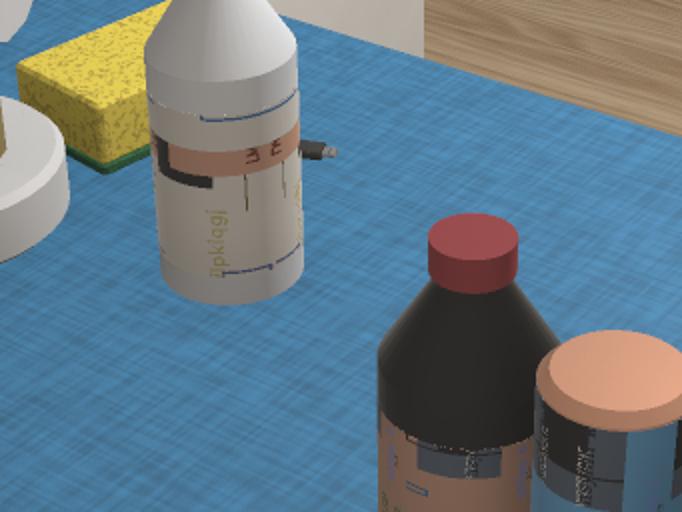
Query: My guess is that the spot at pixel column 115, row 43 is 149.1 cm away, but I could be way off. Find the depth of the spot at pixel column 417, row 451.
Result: 69.9 cm
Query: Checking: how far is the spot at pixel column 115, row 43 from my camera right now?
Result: 108 cm
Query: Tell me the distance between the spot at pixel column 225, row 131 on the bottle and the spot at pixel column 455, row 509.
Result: 25.1 cm
